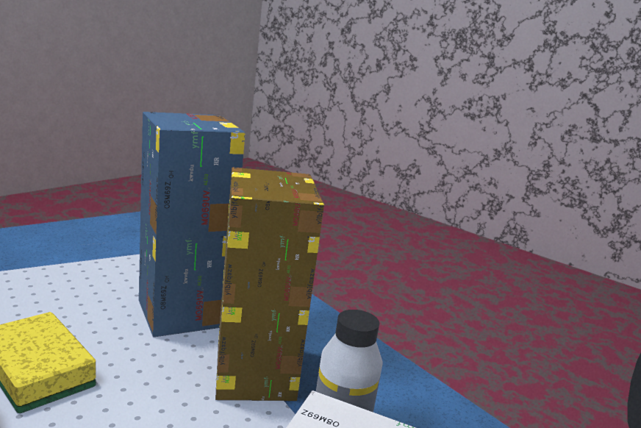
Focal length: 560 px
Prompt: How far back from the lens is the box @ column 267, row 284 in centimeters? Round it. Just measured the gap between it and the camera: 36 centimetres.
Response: 36 centimetres

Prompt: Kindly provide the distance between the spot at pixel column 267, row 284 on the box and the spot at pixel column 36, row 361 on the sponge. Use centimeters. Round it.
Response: 16 centimetres

